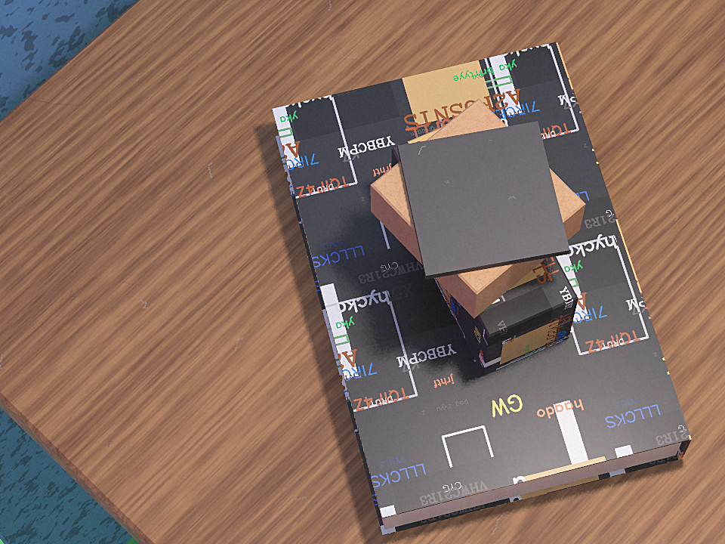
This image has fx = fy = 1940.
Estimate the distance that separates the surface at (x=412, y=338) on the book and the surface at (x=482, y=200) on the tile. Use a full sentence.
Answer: In the real scene, the surface at (x=412, y=338) on the book and the surface at (x=482, y=200) on the tile are separated by 88 mm, point to point.
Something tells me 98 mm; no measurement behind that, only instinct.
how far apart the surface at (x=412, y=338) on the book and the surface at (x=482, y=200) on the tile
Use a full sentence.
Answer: The 3D distance between the surface at (x=412, y=338) on the book and the surface at (x=482, y=200) on the tile comes to 88 mm.
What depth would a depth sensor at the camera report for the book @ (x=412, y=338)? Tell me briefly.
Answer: The book @ (x=412, y=338) sits 826 mm from the camera.
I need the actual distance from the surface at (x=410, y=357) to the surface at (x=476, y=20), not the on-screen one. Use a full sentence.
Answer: The direct distance between the surface at (x=410, y=357) and the surface at (x=476, y=20) works out to 185 mm.
